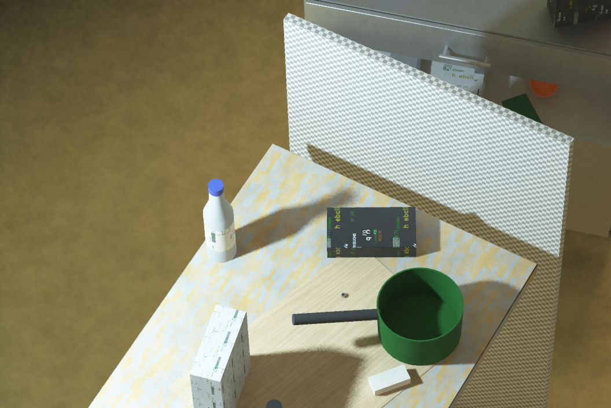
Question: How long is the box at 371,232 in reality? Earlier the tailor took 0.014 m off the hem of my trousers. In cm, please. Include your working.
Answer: Distance from the camera ≈ 547.7 cm
Endpoints: (327, 232), (415, 231)
Span in pixels = √((415 - 327)² + (232 - 231)²) = 88 px
Focal length ≈ 2730 px
Physical span = distance from the camera × span in pixels / focal length = 547.7 × 88 / 2730 = 17.7 cm
